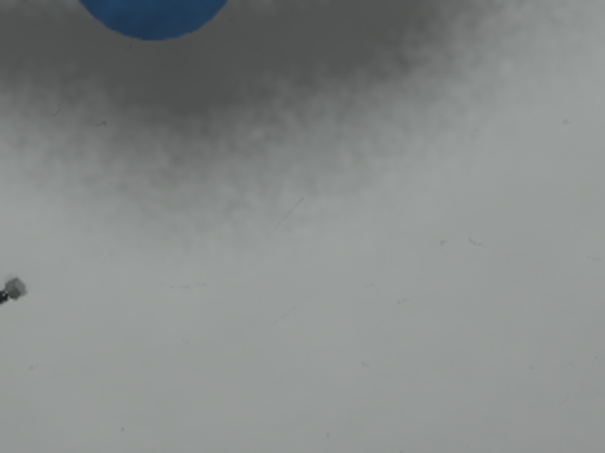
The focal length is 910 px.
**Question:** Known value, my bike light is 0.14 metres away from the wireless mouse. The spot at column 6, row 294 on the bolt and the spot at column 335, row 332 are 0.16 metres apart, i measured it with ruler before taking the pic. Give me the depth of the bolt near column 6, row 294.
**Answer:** ~0.41 metres

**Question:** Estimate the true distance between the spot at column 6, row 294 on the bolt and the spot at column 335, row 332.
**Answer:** 0.16 metres

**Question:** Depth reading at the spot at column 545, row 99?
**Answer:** ~0.395 metres

